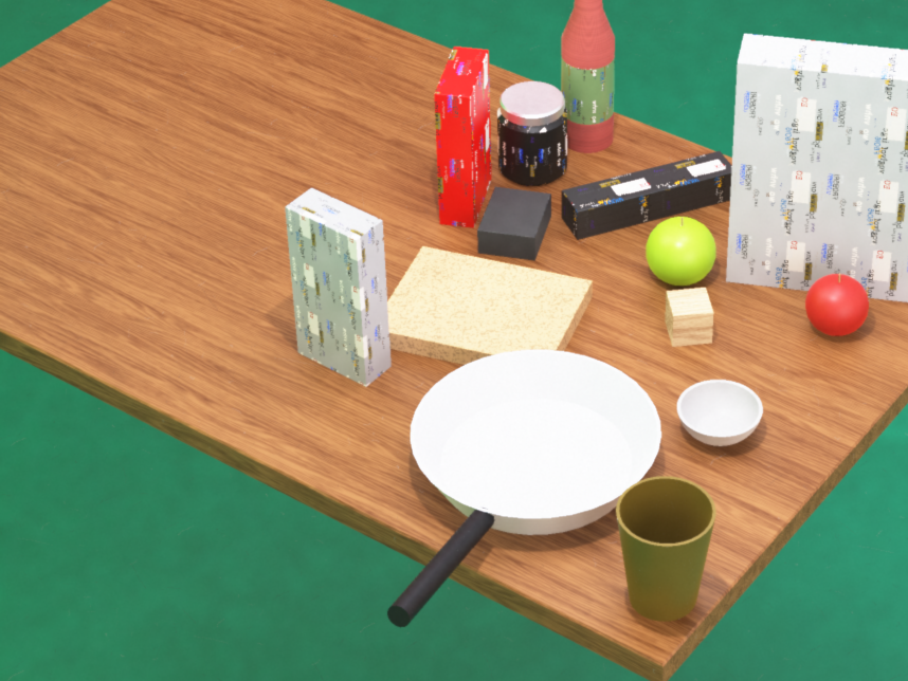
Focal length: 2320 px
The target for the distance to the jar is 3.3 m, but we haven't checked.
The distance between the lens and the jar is 2.6 m.
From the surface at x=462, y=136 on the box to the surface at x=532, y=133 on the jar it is 0.1 m.
